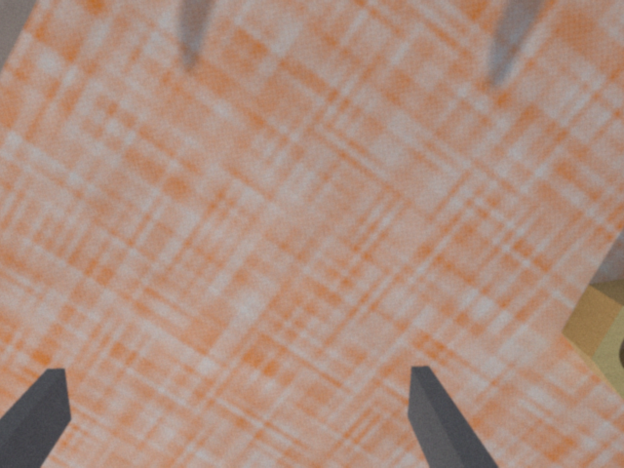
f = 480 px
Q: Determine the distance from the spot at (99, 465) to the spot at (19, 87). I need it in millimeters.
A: 165 millimeters.
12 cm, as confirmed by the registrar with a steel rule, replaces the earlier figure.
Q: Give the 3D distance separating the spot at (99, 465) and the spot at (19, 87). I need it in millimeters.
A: 120 millimeters.
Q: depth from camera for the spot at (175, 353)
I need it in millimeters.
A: 143 millimeters.
